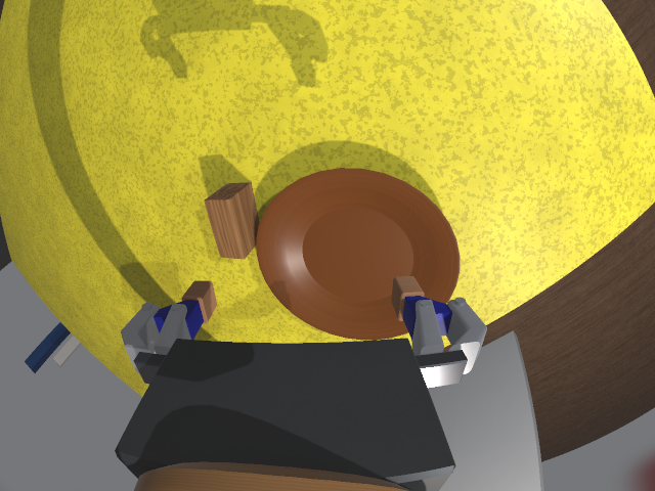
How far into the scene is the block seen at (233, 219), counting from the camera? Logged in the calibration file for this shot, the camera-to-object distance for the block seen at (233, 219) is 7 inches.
7 inches
